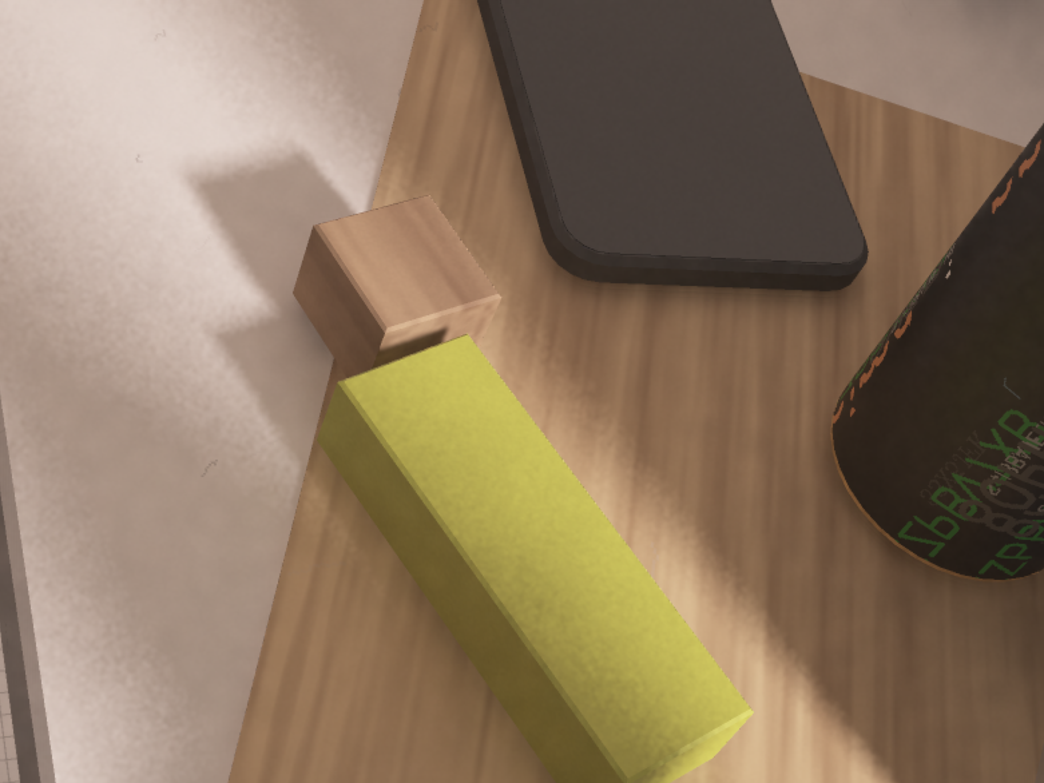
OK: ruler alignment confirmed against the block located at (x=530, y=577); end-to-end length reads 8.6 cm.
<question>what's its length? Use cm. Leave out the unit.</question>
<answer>8.6</answer>
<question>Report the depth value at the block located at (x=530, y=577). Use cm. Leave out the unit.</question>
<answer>28.6</answer>
